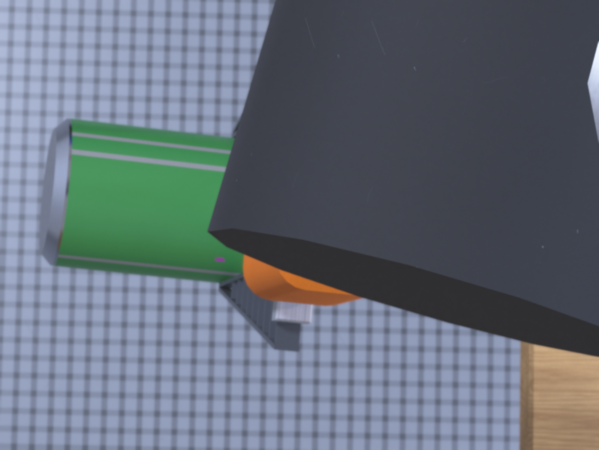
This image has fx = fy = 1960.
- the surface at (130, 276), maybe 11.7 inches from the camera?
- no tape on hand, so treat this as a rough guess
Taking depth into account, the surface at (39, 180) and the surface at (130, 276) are 4.4 inches apart.
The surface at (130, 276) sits 65.4 inches from the camera.
